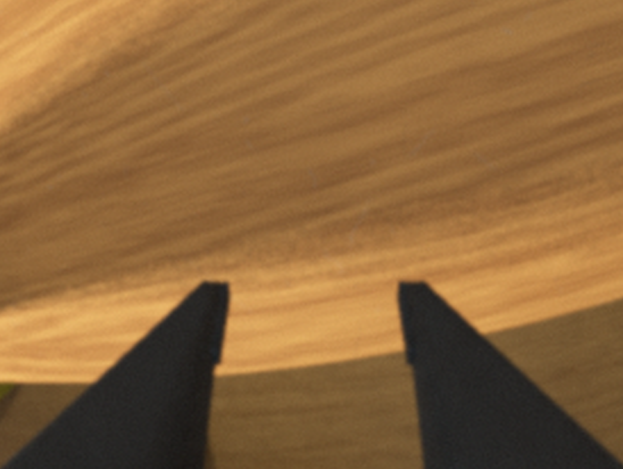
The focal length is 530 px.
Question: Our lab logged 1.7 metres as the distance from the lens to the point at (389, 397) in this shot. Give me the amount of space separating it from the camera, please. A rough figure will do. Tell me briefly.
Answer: The point at (389, 397) is at a depth of 1.7 metres.

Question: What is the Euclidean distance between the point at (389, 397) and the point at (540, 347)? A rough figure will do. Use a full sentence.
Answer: In the real scene, the point at (389, 397) and the point at (540, 347) are separated by 0.51 metres, point to point.

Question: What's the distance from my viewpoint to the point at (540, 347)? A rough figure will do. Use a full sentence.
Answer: Along the camera's viewing axis, the point at (540, 347) is 1.49 metres out.

